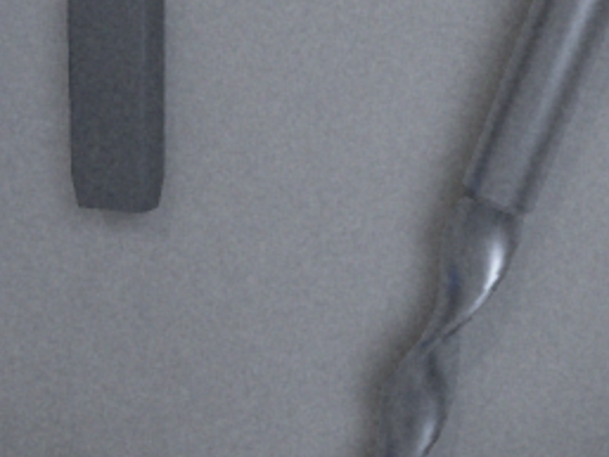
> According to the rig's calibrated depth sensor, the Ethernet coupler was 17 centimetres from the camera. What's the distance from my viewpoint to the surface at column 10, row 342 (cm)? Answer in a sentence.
Measured from the camera, the surface at column 10, row 342 is 18.8 cm away.
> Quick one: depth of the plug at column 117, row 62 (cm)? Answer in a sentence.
In camera coordinates, the plug at column 117, row 62 has a depth of 16 cm.
